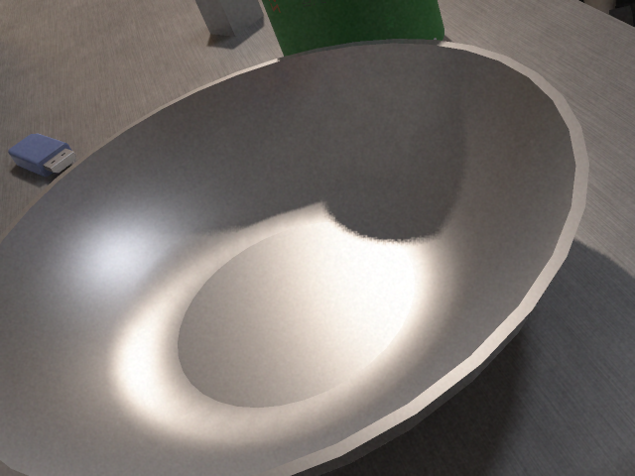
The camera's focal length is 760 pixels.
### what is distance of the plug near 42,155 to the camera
372 mm

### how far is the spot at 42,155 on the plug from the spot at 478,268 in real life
245 mm

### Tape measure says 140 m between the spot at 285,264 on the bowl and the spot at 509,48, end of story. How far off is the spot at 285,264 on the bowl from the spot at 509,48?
That 140 m doesn't fit this picture. I'd estimate 144 mm.

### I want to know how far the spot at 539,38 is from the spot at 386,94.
92 mm

